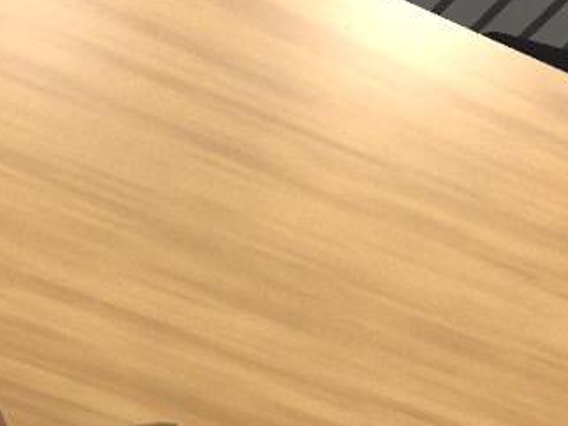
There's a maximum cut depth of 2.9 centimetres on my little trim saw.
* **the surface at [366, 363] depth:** 18.6 centimetres
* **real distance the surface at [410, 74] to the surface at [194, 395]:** 8.5 centimetres
